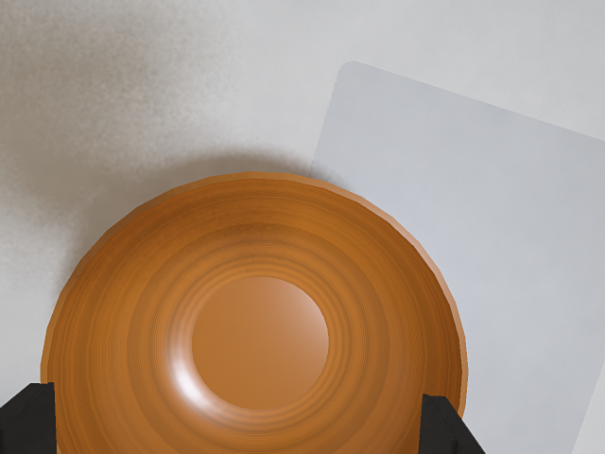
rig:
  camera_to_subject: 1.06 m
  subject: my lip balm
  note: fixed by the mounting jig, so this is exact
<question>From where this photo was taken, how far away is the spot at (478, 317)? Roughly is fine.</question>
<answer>0.26 m</answer>
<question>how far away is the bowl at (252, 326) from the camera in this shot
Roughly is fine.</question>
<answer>0.25 m</answer>
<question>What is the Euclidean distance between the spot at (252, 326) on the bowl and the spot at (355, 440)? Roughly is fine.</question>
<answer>0.08 m</answer>
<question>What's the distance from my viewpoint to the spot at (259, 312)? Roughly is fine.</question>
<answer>0.24 m</answer>
